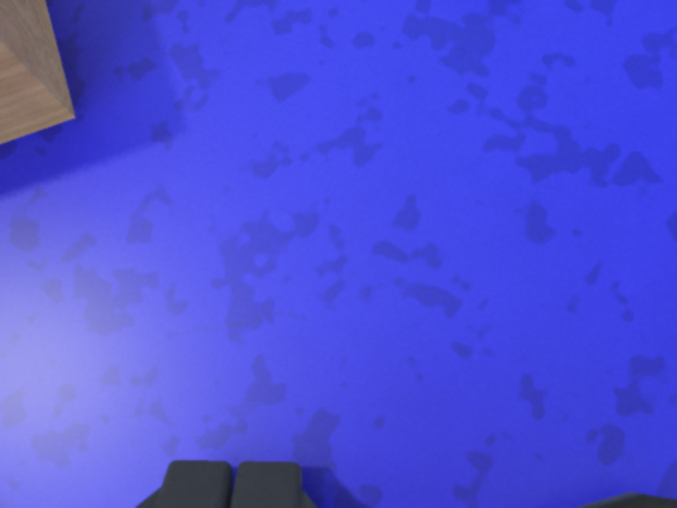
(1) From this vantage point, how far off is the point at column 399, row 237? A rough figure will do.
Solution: 12 cm
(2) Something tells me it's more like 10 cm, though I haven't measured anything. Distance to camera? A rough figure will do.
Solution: 12 cm
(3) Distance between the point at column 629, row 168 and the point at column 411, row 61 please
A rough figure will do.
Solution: 4 cm
